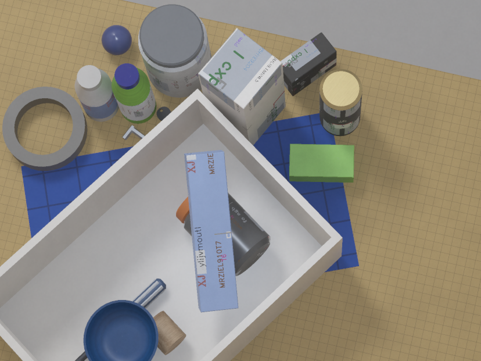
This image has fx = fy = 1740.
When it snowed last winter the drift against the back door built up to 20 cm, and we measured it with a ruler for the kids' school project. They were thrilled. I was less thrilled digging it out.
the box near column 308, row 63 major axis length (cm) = 8
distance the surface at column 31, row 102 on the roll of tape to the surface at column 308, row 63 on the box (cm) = 37
